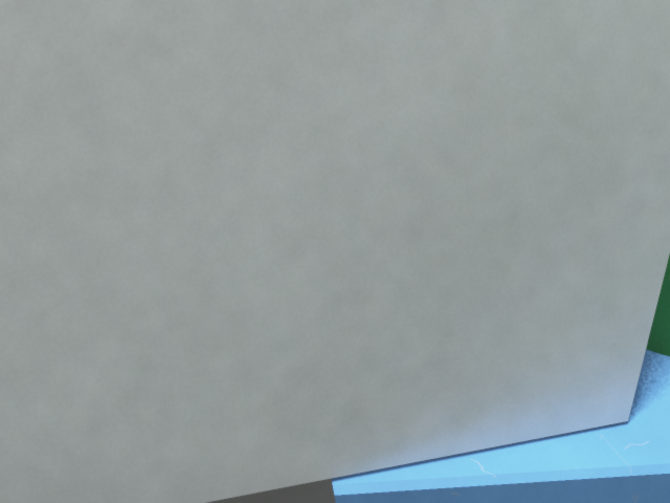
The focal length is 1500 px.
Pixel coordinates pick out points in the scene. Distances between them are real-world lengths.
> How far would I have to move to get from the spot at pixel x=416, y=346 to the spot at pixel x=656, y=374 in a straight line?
13cm
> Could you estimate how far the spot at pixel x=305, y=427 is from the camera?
37.3cm
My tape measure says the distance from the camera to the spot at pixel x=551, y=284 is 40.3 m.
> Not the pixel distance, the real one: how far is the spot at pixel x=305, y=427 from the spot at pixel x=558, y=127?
10cm
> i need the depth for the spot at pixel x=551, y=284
About 40.3cm, going by the photo. Is 40.3 m a typo?
